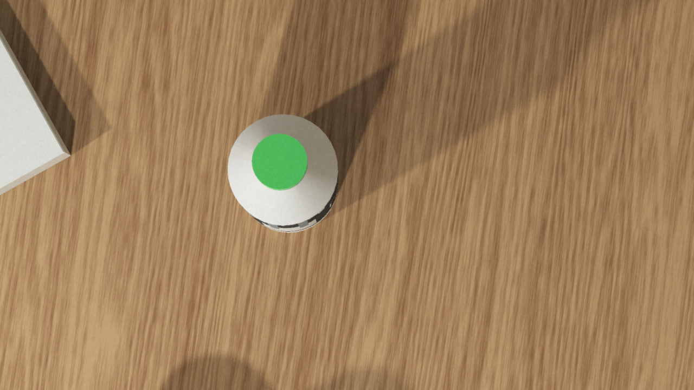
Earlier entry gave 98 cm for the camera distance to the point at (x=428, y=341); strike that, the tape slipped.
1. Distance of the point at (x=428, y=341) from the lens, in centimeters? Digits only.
116
